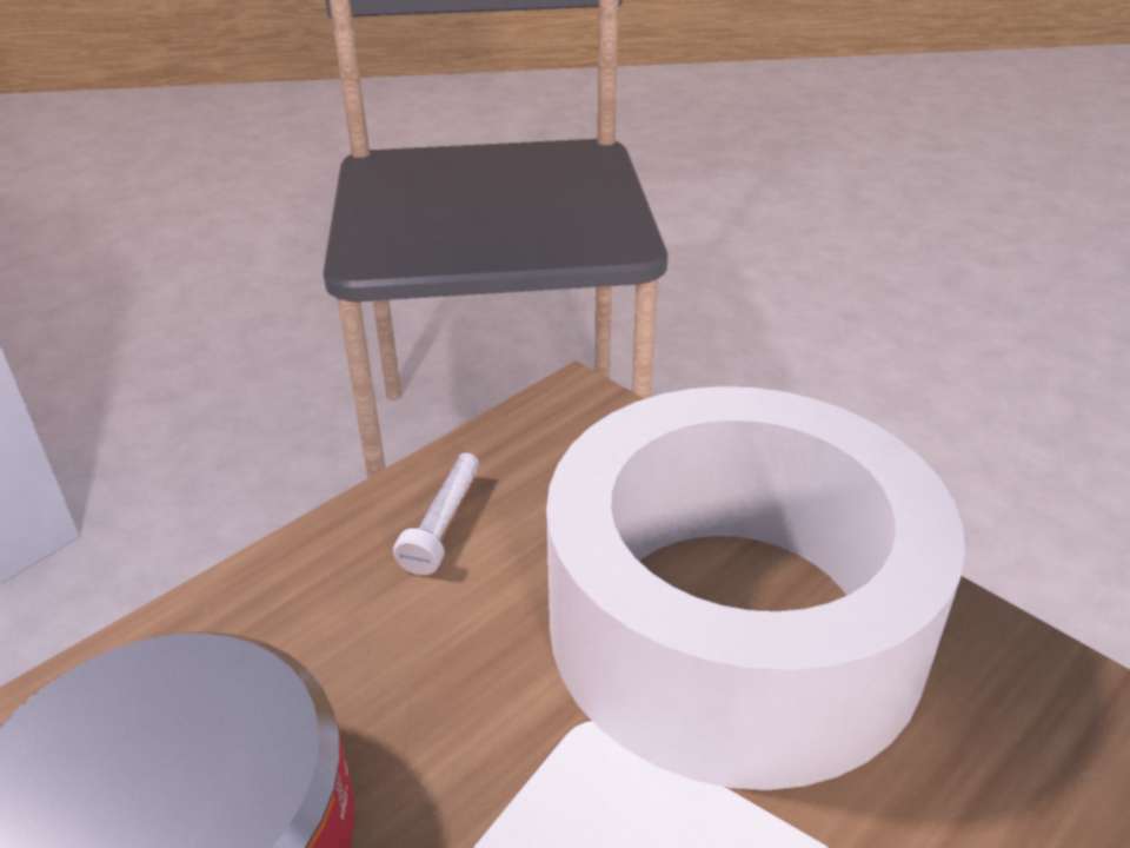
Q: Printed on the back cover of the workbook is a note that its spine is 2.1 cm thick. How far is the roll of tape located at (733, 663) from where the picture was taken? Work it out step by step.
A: True size ≈ 10.3 cm
Endpoints: (548, 521), (935, 650)
Size in pixels = √((935 − 548)² + (650 − 521)²) = 408 px
Focal length ≈ 1010 px
Distance = focal length × true size ÷ size in pixels = 1010 × 10.3 ÷ 408 = 25.5 cm
